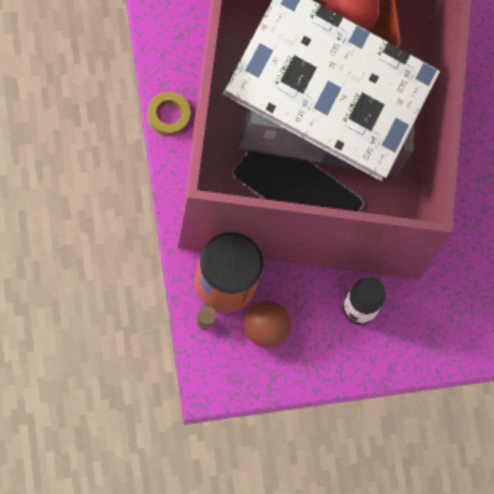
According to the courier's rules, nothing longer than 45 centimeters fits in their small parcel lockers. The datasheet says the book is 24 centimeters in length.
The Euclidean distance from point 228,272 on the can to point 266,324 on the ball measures 10 centimeters.
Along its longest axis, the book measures 24 centimeters.
